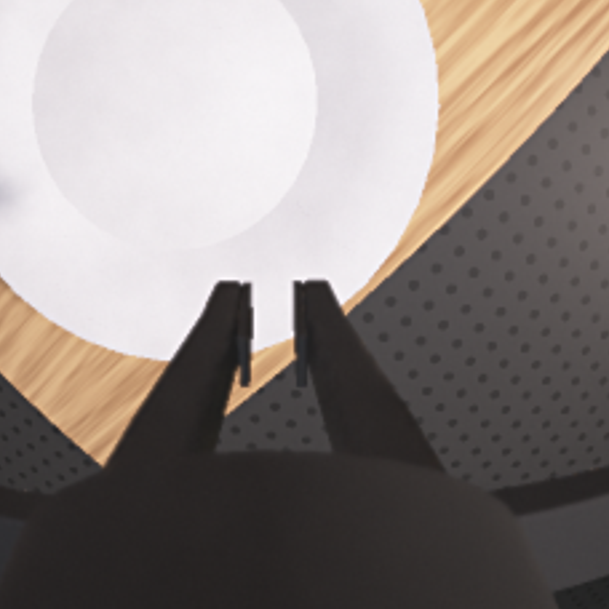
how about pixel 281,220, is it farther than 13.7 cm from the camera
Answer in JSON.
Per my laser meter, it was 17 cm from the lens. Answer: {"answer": true}
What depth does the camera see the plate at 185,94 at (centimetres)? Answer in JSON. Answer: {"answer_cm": 15.7}
